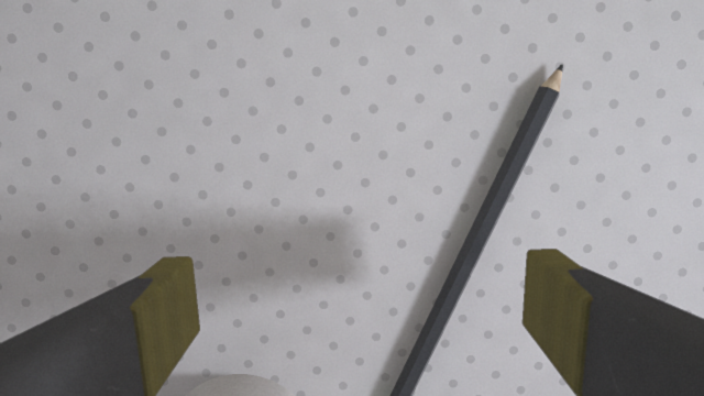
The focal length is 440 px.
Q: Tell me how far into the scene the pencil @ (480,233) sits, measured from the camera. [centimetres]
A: 14.1 cm
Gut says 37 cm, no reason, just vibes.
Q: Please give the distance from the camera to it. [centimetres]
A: 14.1 cm
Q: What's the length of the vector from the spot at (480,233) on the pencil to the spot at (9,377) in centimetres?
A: 12.1 cm
